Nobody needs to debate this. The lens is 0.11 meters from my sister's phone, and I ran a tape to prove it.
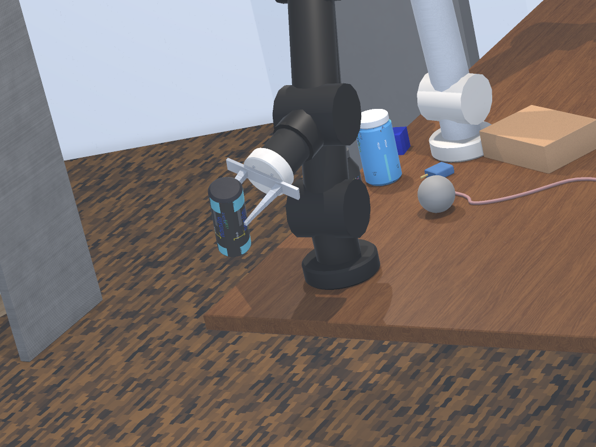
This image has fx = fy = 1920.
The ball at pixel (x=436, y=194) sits 3.4 meters from the camera.
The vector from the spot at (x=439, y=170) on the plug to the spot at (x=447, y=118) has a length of 0.1 meters.
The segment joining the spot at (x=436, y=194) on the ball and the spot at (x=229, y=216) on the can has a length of 0.6 meters.
